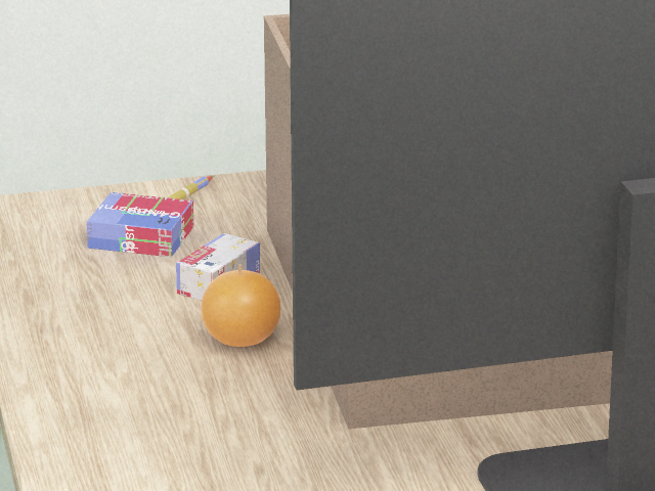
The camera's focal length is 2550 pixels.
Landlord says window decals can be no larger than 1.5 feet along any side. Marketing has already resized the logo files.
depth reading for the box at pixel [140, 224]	7.9 feet.
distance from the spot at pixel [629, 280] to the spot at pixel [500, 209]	0.4 feet.
